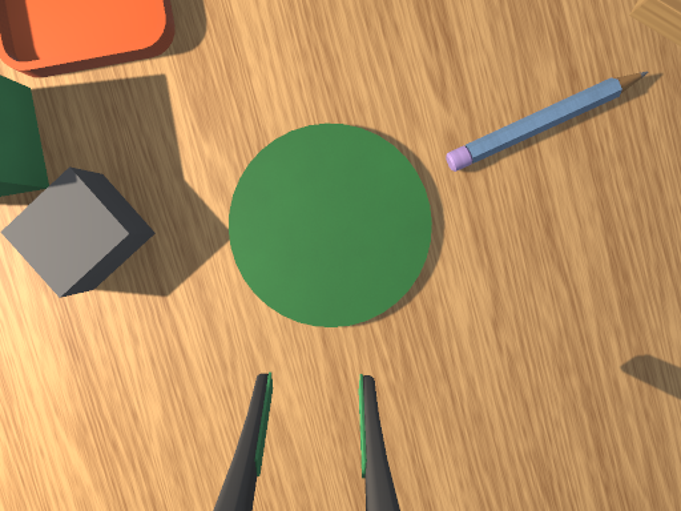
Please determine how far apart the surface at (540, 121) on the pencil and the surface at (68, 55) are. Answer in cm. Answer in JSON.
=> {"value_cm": 21.8}
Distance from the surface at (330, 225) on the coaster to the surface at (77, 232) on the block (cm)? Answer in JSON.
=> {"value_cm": 11.2}
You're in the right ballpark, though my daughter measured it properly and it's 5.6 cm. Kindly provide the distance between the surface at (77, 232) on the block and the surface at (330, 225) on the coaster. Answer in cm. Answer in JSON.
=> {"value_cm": 5.6}
